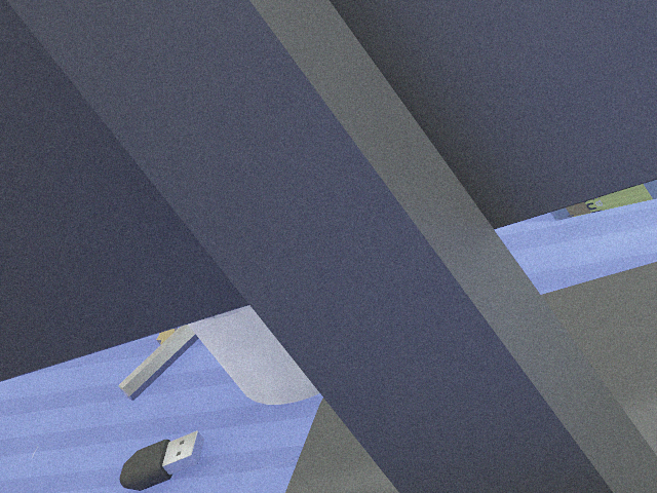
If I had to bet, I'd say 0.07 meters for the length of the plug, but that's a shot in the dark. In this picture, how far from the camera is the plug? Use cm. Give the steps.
Physical size ≈ 3.1 cm
Edge pixels: (119, 478), (202, 445)
Size in pixels = √((202 − 119)² + (478 − 445)²) = 89 px
Focal length ≈ 2360 px
Distance = focal length × physical size / size in pixels = 2360 × 3.1 / 89 = 82.2 cm
